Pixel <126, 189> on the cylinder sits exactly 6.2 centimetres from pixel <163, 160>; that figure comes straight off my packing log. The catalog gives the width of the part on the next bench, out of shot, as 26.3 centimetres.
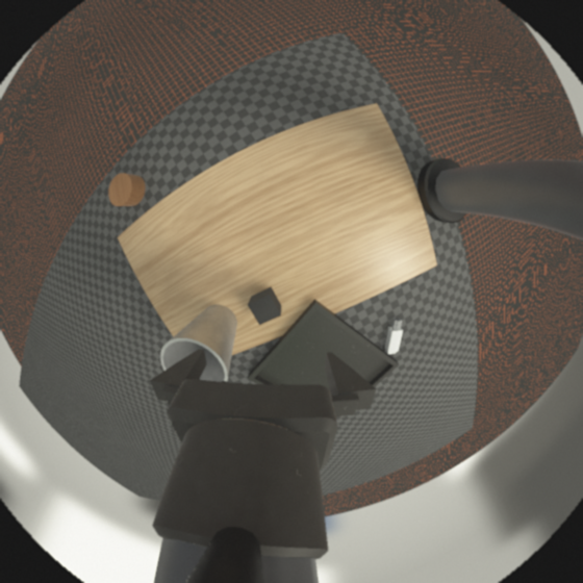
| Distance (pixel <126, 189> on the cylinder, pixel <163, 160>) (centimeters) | 6.2 |
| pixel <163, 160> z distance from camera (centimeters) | 22.2 |
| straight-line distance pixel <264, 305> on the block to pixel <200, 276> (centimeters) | 9.8 |
